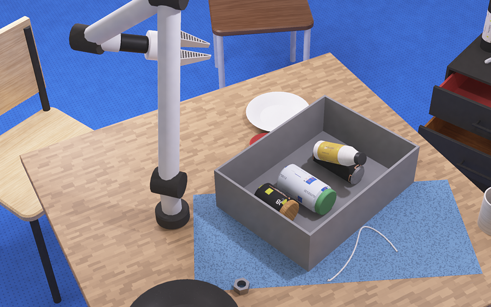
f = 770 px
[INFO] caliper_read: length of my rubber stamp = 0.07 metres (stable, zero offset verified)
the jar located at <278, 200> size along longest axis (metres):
0.11
